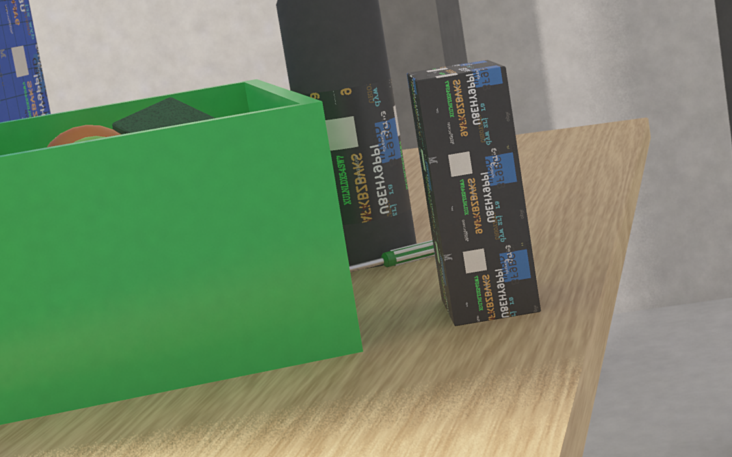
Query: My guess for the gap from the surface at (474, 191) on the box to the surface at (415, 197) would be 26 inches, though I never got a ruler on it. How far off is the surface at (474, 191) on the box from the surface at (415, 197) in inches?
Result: 25 inches
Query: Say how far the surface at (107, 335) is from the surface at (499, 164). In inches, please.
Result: 11.2 inches
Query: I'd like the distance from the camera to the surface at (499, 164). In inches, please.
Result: 41.3 inches
